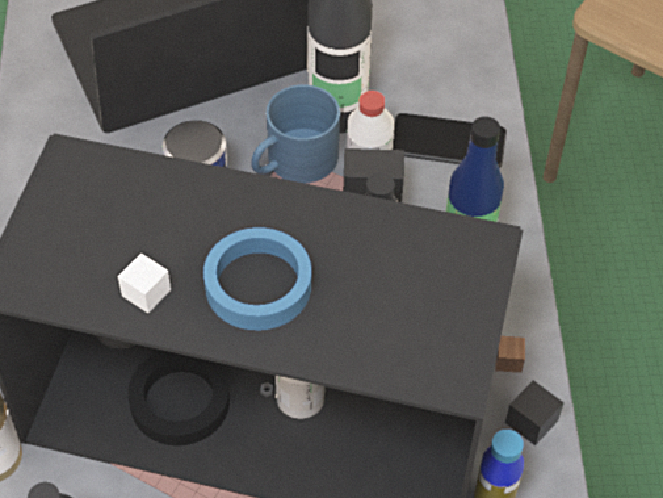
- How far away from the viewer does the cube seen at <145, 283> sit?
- Roughly 1.21 m
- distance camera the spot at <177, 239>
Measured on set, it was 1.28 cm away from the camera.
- 1.28 cm can't be right. It looks like about 1.28 m.
